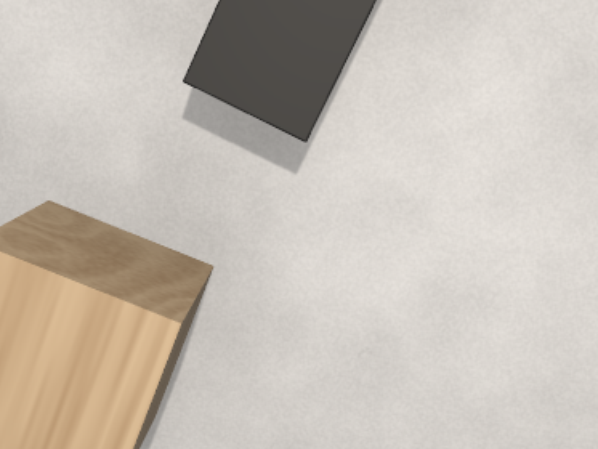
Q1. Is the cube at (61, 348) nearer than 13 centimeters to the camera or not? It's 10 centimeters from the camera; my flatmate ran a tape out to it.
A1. Yes

